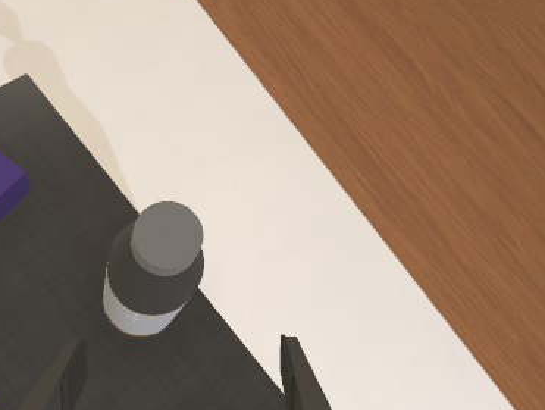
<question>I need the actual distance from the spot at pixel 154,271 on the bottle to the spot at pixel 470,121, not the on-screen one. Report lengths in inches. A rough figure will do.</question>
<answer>63</answer>
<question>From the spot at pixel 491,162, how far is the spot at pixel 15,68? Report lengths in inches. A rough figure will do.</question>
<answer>59</answer>
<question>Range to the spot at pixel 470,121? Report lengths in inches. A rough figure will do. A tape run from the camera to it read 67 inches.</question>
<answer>67</answer>
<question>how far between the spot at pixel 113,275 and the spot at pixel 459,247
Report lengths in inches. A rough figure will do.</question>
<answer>54</answer>
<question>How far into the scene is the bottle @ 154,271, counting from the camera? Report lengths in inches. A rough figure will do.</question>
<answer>10</answer>
